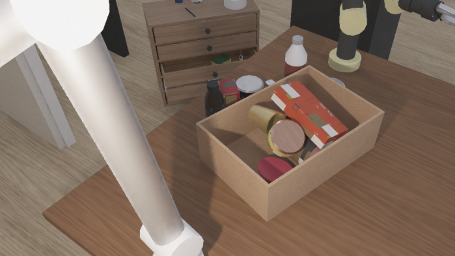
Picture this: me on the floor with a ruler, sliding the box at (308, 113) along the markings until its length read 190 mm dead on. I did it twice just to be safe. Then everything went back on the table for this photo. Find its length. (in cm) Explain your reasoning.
Physical span = 19.0 cm (given)
There's nothing to calculate: the length is 19.0 cm.
